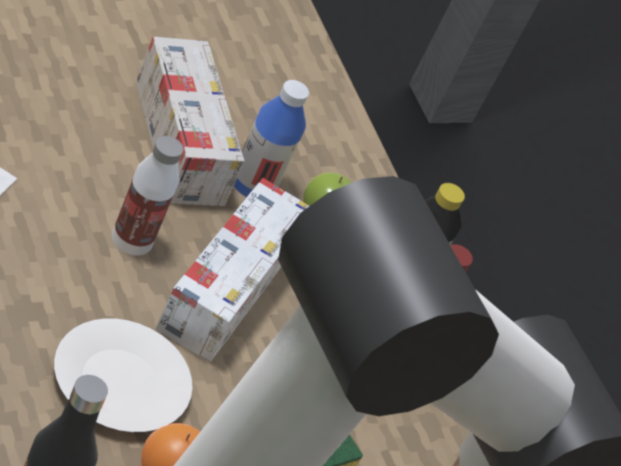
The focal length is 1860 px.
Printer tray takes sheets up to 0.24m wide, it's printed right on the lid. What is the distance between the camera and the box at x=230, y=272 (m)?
Approximately 1.99m.

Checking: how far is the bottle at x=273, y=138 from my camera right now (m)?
2.11m or so.

